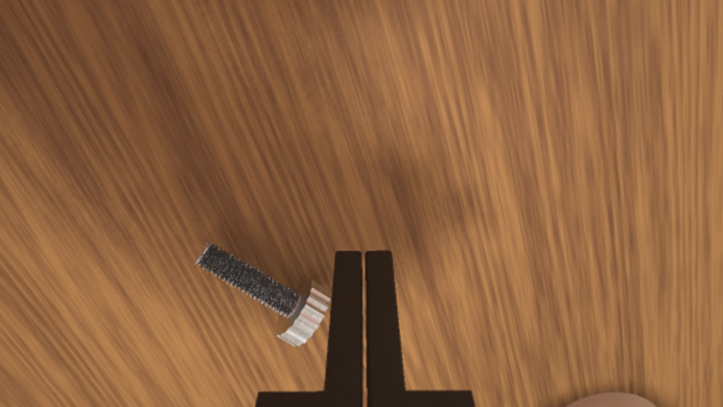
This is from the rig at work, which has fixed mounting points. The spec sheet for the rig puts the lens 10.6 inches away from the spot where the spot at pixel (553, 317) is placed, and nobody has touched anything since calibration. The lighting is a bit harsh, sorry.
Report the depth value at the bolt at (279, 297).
9.4 inches from the camera.
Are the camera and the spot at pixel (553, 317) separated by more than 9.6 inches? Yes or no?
Yes.
